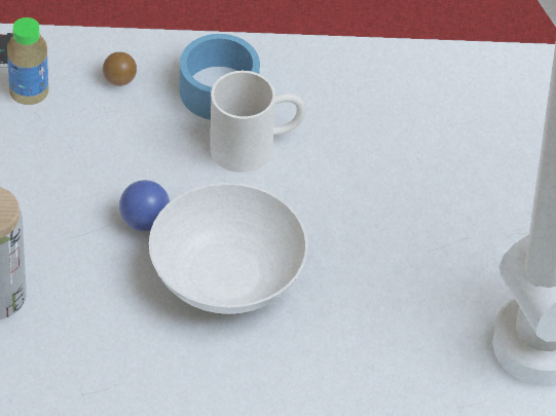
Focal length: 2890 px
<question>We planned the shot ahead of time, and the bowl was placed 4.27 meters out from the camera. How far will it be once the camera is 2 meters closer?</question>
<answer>2.27 meters</answer>
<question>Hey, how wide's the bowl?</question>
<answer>0.23 meters</answer>
